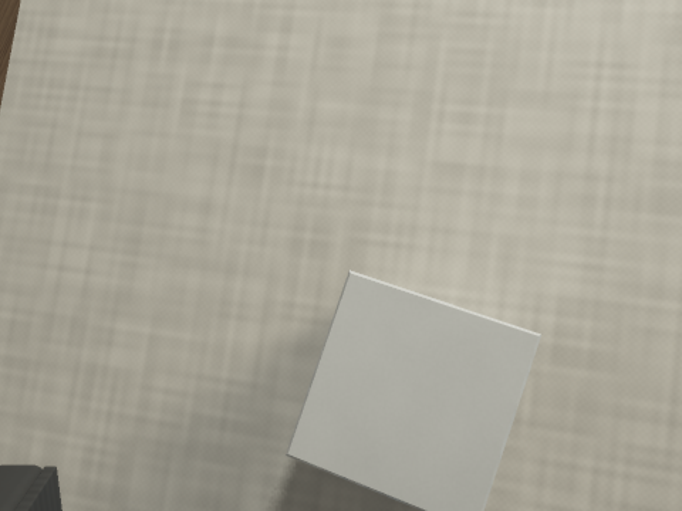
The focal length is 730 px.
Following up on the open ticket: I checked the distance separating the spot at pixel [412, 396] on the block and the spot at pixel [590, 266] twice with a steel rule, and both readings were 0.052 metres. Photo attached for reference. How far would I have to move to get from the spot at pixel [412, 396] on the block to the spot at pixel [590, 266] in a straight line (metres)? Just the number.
0.052
